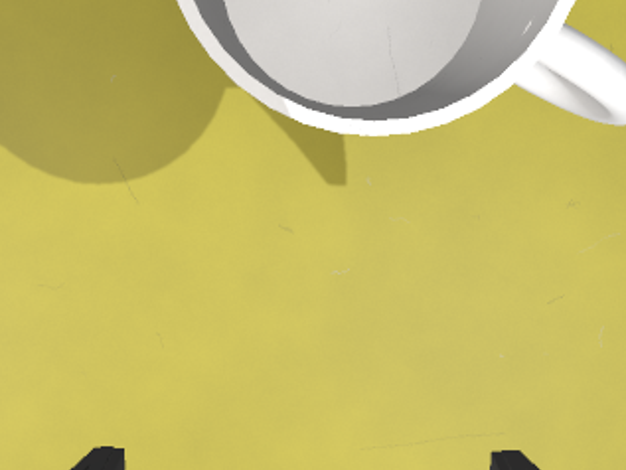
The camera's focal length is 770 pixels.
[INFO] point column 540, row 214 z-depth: 24 centimeters
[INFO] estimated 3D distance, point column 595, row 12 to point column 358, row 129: 12 centimeters
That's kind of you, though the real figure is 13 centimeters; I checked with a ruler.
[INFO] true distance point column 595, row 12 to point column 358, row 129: 13 centimeters
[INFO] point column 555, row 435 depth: 28 centimeters
